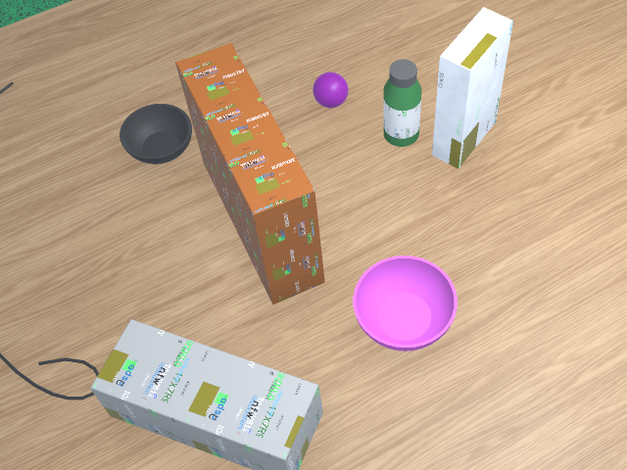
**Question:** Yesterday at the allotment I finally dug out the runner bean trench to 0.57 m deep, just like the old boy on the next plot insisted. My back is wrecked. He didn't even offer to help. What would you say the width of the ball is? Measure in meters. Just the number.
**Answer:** 0.041

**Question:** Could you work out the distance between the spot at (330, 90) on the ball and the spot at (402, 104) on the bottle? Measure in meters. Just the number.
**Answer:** 0.104

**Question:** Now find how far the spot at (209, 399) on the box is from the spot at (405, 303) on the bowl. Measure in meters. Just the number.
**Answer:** 0.228

